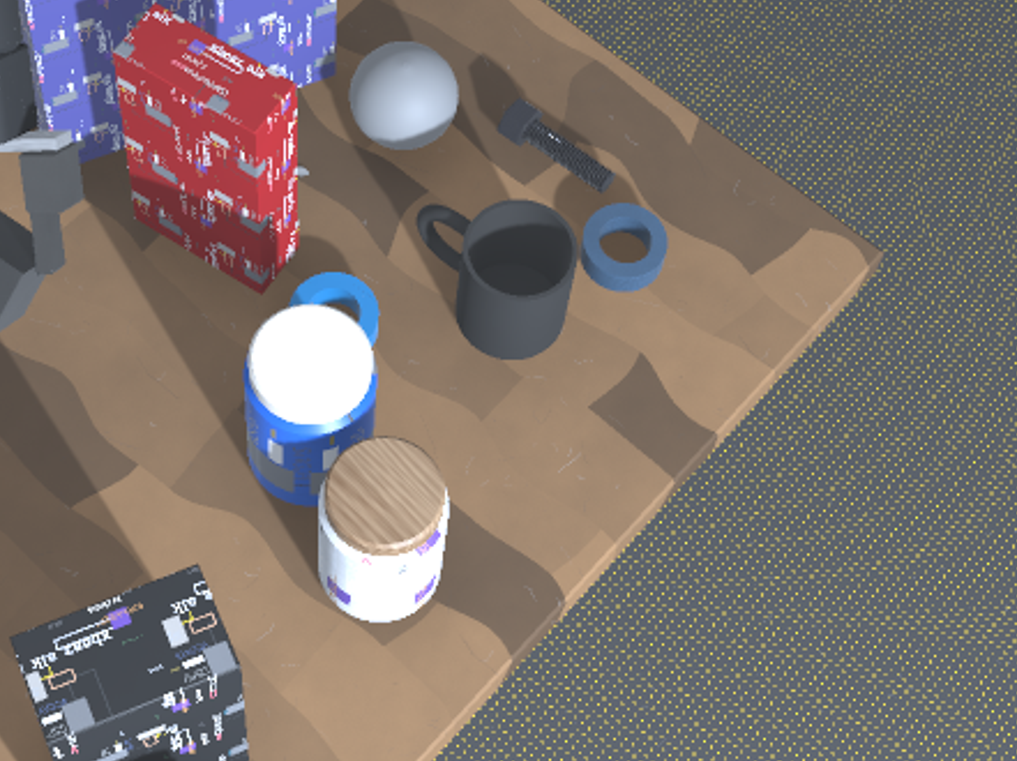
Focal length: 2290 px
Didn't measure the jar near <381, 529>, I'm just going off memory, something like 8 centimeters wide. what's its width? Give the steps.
Depth ≈ 120.2 cm
Opposite edges: (319, 529), (446, 529)
Apparent size = 446 − 319 = 127 px
Actual size = depth × apparent size / focal length = 120.2 × 127 / 2290 = 6.7 cm
